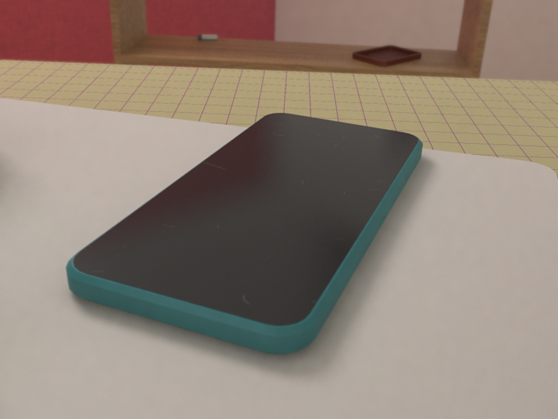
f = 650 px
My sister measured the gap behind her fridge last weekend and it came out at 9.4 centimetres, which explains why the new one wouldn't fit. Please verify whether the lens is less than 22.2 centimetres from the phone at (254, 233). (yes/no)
Yes.
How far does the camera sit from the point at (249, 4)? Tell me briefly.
349.6 centimetres from the camera.
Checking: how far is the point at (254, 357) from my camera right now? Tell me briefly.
It's about 15.4 centimetres away.
